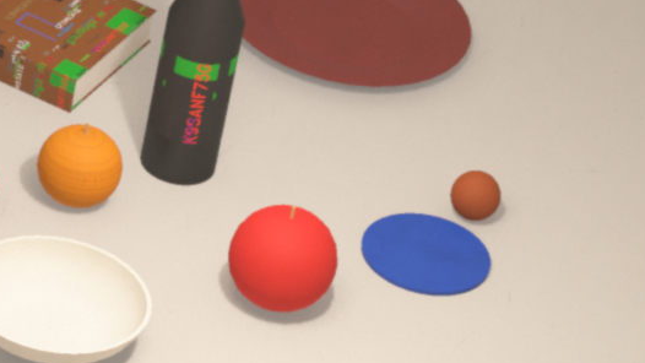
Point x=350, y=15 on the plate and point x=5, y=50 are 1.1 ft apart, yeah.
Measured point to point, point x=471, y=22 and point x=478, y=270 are 1.2 ft apart.
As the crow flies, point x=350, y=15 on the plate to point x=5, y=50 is 1.1 ft.
